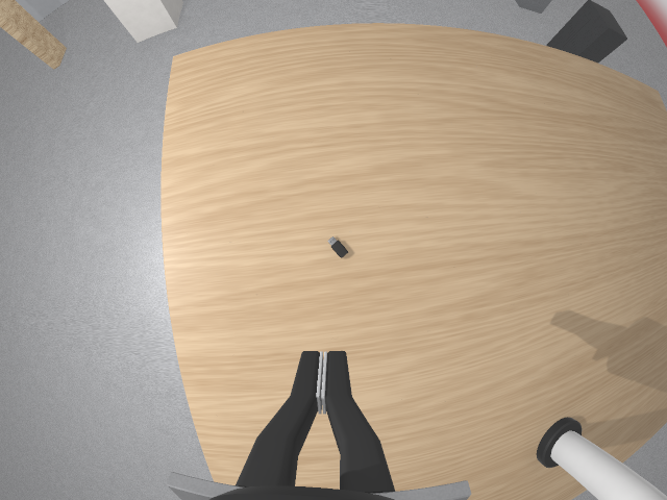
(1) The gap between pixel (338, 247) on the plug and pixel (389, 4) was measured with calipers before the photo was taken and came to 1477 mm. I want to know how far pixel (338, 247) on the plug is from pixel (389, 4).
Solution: I get 1477 mm.
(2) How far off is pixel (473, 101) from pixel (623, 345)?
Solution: Straight line: 498 mm.
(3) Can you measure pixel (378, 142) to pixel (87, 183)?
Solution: It comes to 1393 mm.
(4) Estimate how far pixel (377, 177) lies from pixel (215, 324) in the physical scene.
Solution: Straight line: 257 mm.
